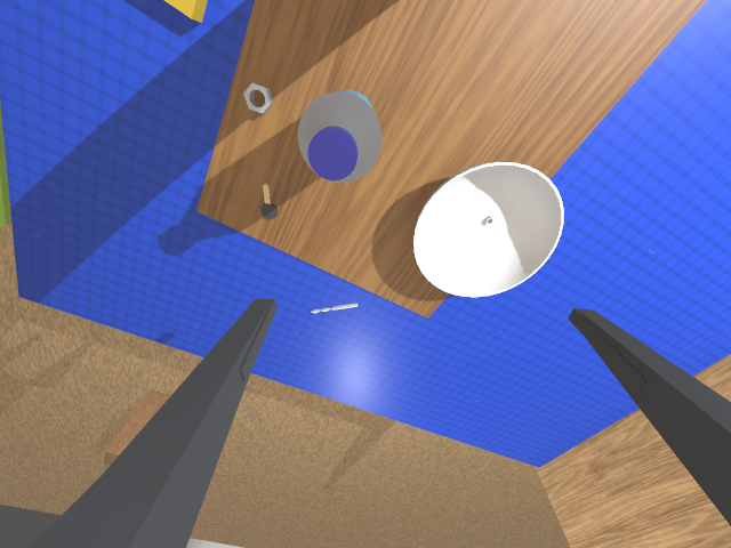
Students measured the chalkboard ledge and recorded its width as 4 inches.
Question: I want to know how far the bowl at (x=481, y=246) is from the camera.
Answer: 17 inches

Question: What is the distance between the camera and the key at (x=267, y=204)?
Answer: 16 inches

